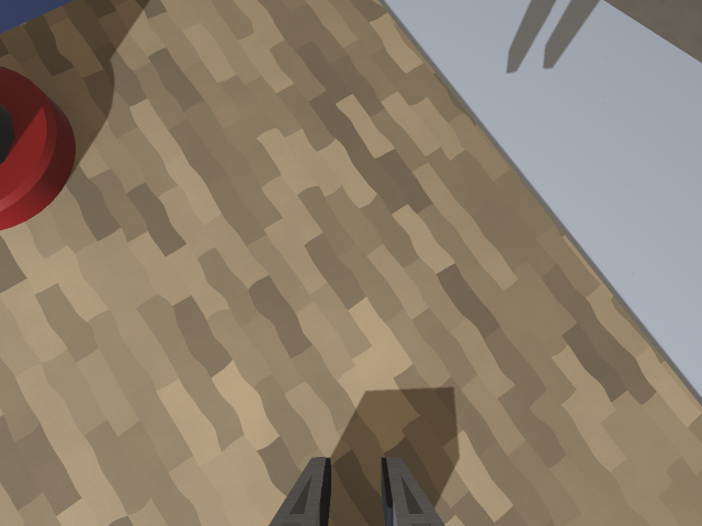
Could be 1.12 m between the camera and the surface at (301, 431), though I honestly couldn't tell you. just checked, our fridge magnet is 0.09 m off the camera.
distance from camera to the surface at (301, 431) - 0.21 m.
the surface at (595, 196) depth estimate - 0.25 m.
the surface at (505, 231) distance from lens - 0.24 m.
